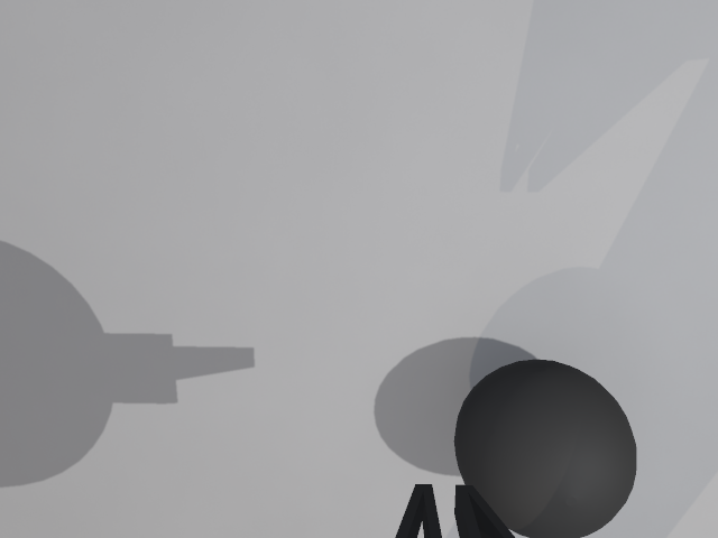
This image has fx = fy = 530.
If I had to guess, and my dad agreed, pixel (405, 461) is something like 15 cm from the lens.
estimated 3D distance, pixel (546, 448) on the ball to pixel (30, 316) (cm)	19
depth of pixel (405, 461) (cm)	21.1
